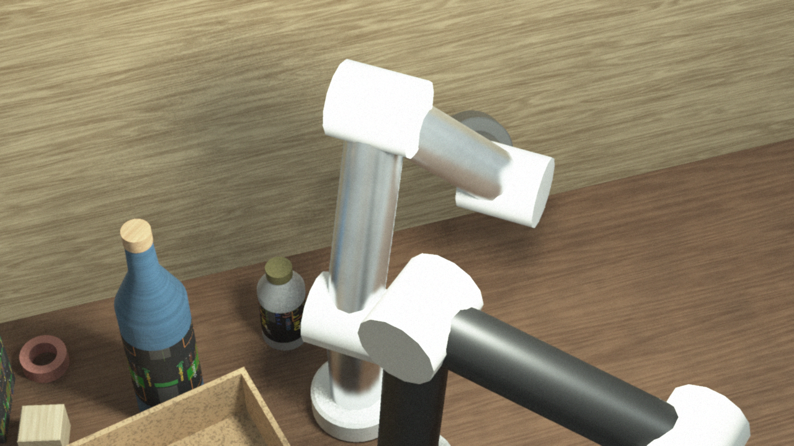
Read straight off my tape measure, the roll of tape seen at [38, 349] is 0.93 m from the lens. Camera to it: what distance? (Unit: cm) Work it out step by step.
Distance from the camera ~ 93.0 cm (given)
There's nothing to calculate: the depth is 93.0 cm.
